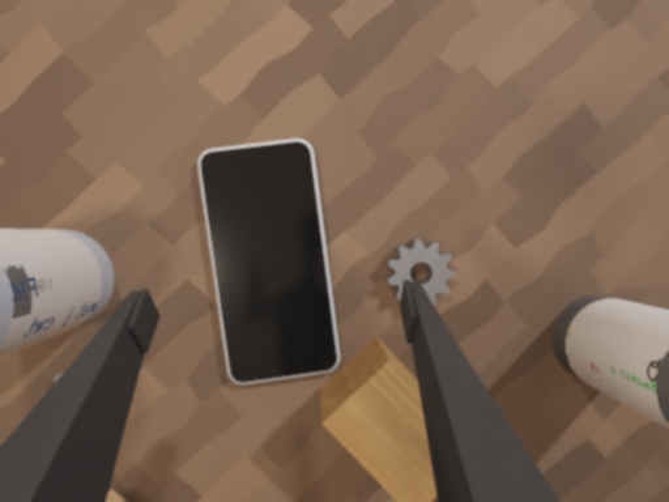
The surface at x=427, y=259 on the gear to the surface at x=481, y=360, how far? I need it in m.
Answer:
0.079 m
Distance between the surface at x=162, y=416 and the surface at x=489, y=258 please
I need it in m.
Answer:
0.234 m
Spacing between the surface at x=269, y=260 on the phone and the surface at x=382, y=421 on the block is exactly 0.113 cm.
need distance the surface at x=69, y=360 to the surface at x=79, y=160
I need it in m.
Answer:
0.125 m
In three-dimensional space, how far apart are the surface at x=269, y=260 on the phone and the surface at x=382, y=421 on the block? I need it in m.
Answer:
About 0.113 m, going by the photo. Is 0.113 cm a typo?
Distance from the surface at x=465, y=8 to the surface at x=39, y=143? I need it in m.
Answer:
0.278 m
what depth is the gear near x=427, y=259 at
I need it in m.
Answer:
0.258 m
